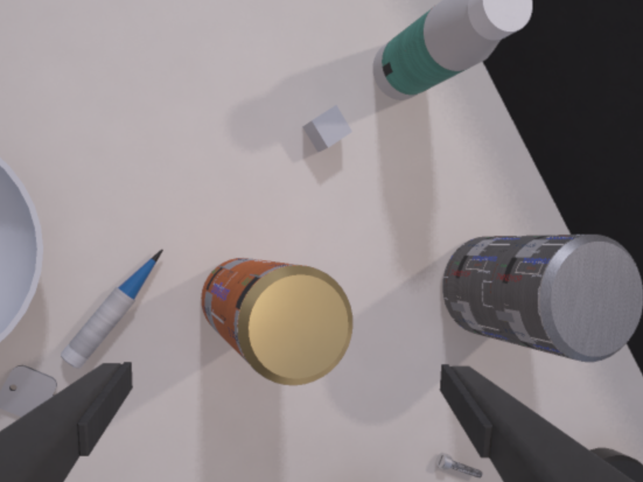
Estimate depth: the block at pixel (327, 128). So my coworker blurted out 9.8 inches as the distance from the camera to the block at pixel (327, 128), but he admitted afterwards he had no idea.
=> 14.4 inches.
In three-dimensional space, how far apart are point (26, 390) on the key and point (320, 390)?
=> 7.3 inches.
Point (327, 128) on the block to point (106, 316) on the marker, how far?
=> 7.1 inches.
